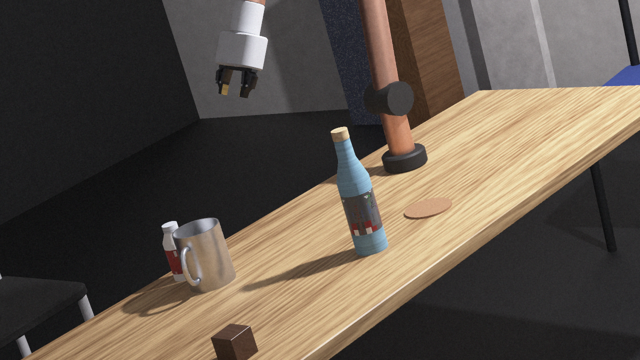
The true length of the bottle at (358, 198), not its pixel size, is 24 cm.
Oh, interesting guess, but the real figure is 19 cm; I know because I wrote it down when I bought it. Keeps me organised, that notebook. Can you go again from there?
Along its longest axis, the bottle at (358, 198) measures 19 cm.
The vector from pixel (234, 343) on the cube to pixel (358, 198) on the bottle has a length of 31 cm.
